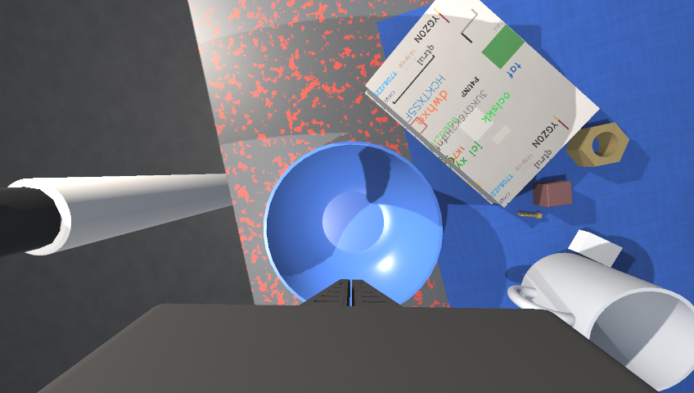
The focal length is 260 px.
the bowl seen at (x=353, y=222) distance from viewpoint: 28.9 cm
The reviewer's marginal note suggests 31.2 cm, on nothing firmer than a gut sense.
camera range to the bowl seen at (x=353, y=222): 28.9 cm
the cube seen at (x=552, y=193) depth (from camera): 25.6 cm
